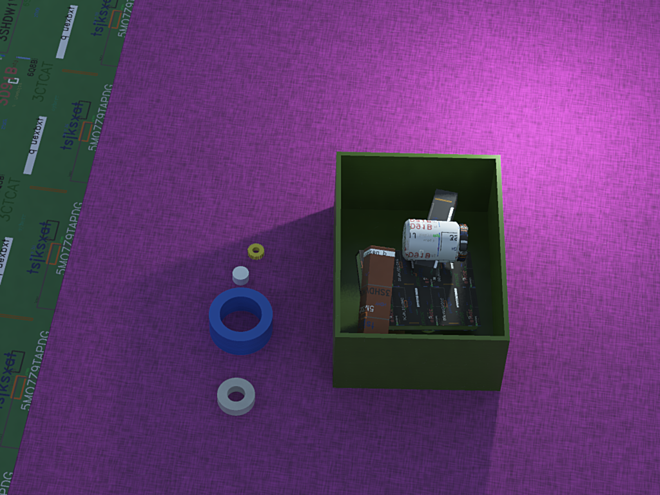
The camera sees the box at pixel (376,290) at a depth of 3.52 m.
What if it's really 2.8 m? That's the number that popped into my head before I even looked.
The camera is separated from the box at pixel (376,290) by 3.52 m.
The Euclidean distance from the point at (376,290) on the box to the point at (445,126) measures 0.53 m.
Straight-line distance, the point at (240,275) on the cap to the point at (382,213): 0.31 m.
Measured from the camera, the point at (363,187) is 3.75 m away.
